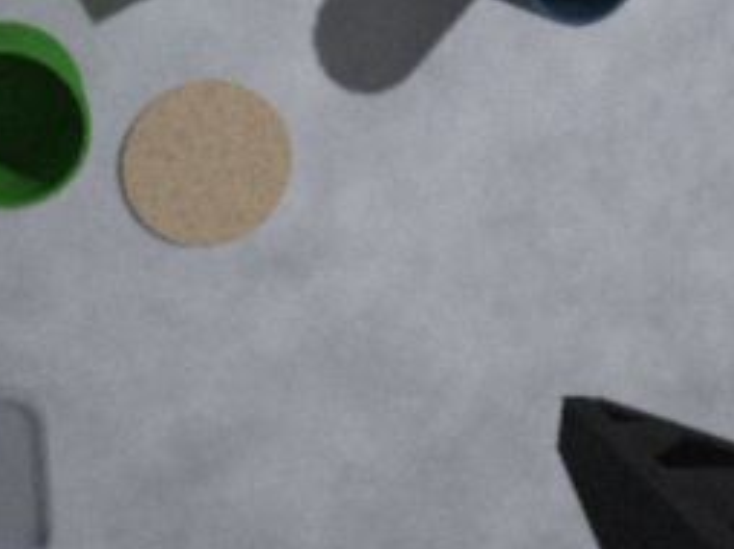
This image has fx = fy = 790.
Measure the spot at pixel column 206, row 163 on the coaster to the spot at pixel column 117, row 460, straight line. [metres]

0.207 m

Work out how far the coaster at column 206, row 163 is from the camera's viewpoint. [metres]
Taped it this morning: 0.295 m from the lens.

0.295 m

